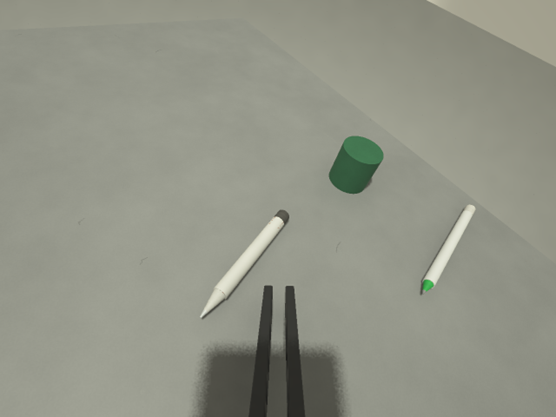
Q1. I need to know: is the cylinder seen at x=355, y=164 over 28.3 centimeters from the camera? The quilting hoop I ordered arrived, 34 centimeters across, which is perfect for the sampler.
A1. No.

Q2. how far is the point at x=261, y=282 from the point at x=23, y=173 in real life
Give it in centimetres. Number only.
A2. 16.8

